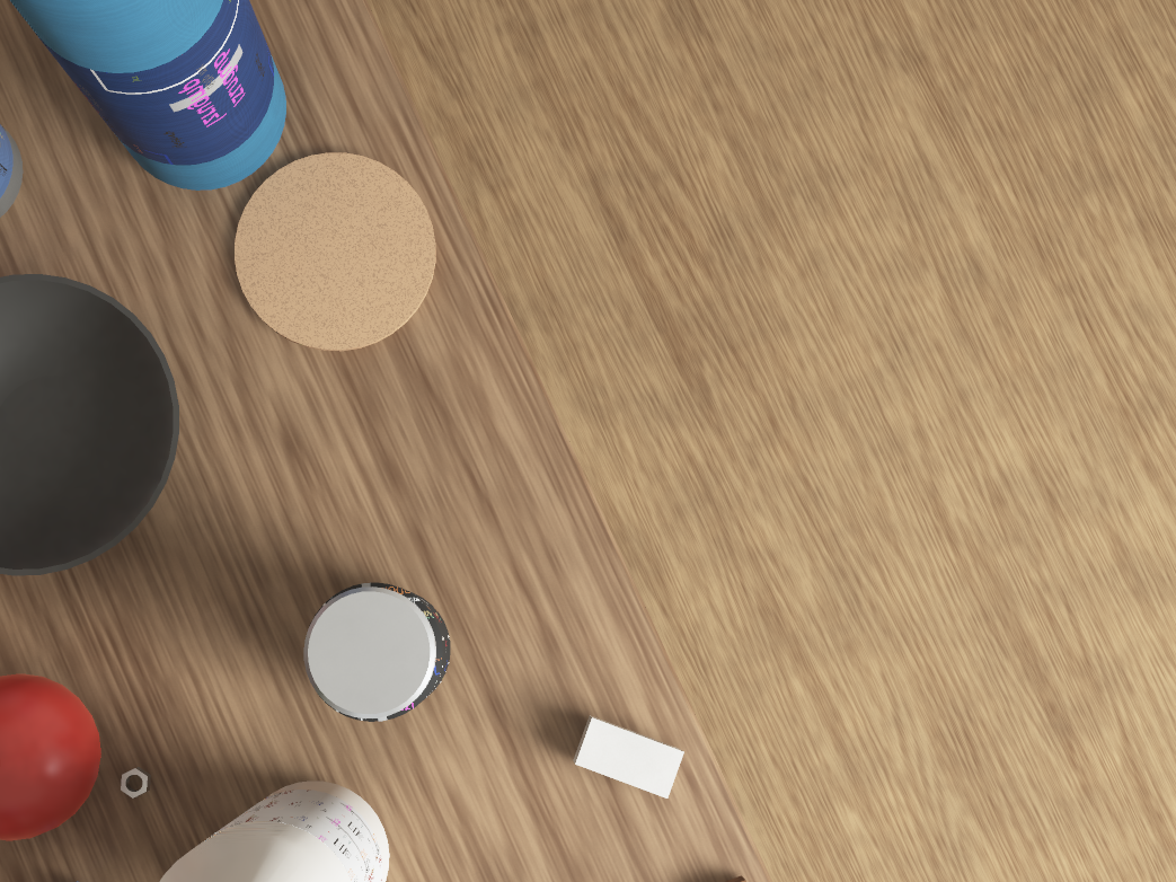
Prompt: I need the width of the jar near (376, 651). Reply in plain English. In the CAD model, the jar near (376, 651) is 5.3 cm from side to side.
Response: The true width of the jar near (376, 651) is 5.3 cm.

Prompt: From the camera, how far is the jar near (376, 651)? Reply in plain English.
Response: Seen from the camera, the jar near (376, 651) lies at a depth of 50.8 cm.

